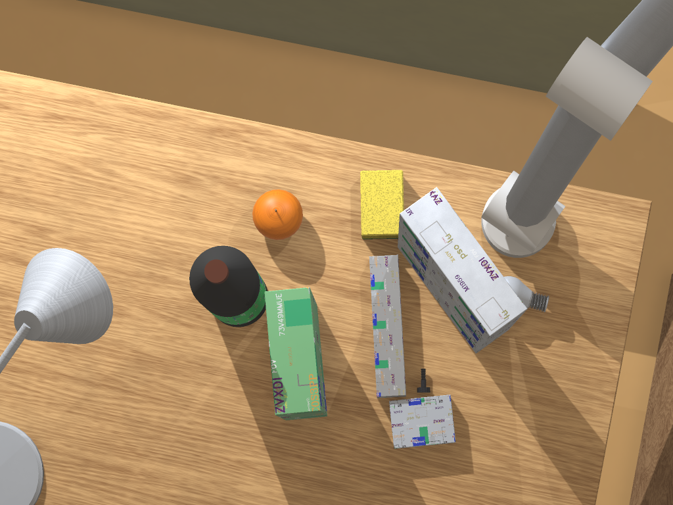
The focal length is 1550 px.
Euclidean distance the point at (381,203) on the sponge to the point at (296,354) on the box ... 0.32 m
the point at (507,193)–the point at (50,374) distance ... 0.72 m
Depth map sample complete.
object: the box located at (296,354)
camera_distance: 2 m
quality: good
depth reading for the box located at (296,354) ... 2 m
